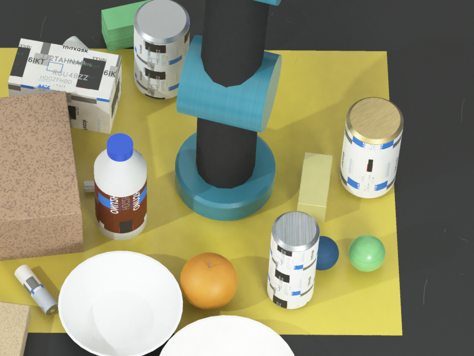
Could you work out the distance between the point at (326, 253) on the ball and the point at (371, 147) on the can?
approx. 0.13 metres

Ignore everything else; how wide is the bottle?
approx. 0.06 metres

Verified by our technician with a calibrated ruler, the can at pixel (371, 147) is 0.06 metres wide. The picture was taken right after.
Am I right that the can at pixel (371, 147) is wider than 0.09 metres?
nope

